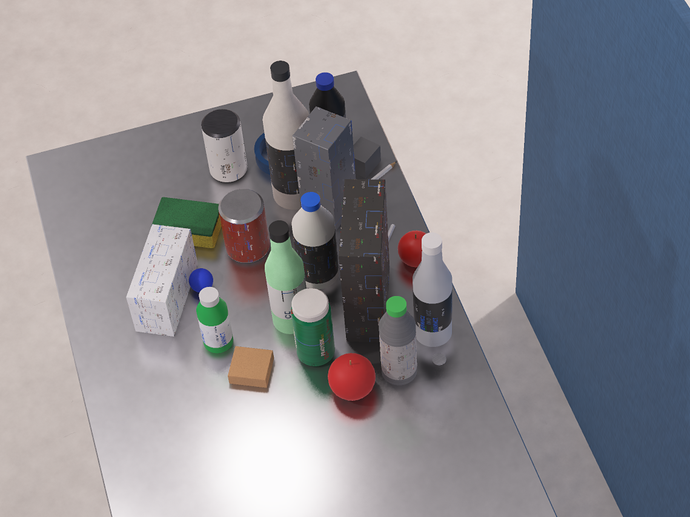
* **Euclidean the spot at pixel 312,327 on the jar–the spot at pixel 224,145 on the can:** 0.4 m
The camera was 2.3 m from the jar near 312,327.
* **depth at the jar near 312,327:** 2.3 m
